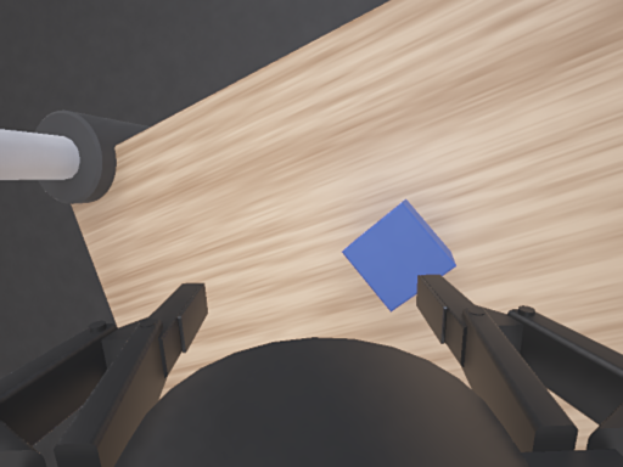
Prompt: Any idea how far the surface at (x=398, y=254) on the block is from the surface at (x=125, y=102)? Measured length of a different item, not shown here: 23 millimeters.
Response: 1438 millimeters

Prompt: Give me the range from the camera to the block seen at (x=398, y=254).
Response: 240 millimeters

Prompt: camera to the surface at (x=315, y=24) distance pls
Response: 1120 millimeters

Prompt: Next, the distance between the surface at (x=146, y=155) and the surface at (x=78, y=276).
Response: 1486 millimeters

